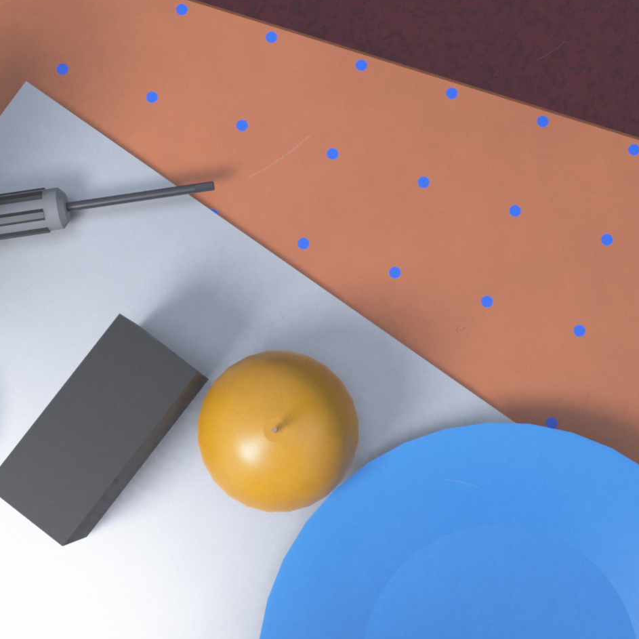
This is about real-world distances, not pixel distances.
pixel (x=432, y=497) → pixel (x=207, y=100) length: 23.6 centimeters.
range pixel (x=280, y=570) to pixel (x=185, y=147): 22.3 centimeters.
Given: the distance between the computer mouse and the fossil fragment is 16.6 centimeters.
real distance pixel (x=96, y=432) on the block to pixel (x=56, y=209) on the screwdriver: 12.2 centimeters.
